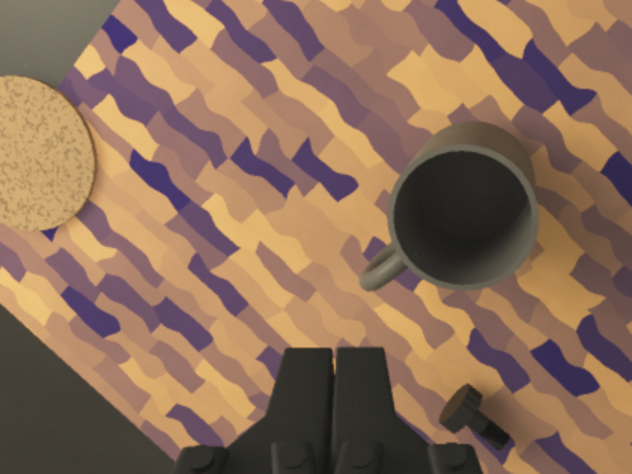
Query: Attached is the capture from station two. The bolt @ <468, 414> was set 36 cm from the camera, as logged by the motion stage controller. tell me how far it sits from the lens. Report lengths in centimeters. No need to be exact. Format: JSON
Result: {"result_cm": 36}
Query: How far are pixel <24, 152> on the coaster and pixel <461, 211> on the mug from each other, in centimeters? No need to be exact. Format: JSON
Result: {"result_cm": 22}
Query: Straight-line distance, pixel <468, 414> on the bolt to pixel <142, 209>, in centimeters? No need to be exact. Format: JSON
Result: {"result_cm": 19}
